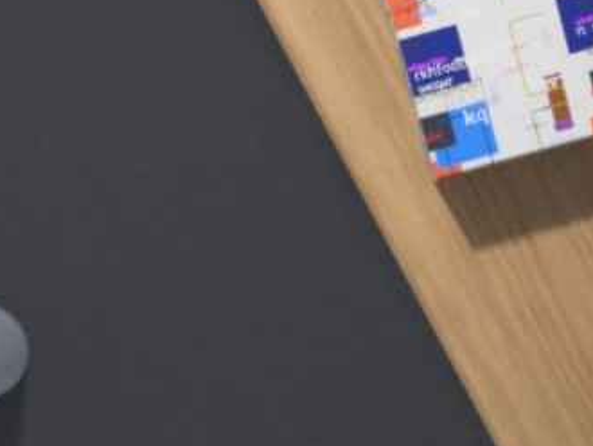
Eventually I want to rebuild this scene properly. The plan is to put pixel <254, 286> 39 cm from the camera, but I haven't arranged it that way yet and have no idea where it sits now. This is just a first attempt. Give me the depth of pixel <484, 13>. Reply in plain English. The distance from the camera to pixel <484, 13> is 32 cm.
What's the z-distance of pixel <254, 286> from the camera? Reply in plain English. Relative to the camera, pixel <254, 286> sits at a depth of 106 cm.
